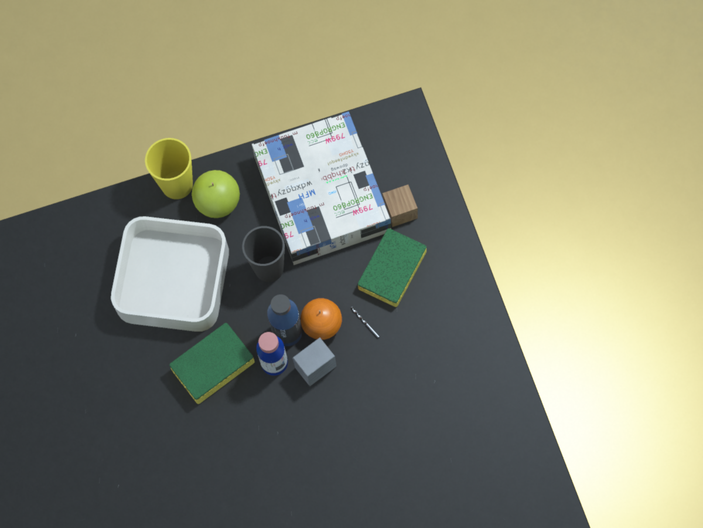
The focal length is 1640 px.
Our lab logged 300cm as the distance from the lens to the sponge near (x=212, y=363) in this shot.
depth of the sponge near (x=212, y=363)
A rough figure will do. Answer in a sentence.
In camera coordinates, the sponge near (x=212, y=363) has a depth of 300cm.

